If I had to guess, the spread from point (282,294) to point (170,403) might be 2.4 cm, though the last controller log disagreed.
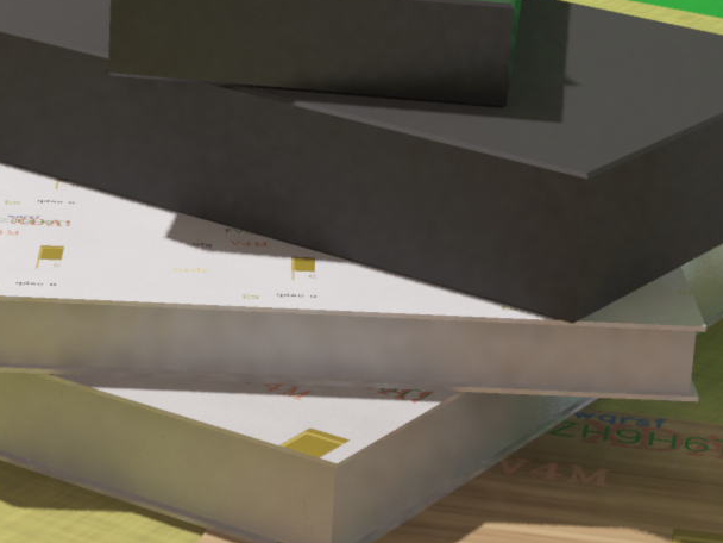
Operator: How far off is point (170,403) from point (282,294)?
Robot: 3.2 cm.
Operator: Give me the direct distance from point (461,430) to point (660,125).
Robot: 7.4 cm.
